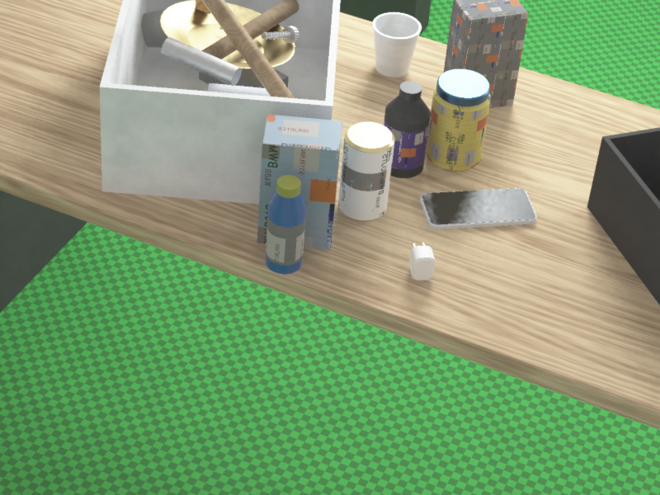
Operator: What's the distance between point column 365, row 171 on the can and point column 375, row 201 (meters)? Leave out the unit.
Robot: 0.06
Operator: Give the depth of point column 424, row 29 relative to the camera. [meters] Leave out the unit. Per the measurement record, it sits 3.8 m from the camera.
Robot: 3.8
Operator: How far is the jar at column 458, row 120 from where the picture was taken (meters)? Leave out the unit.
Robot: 2.25
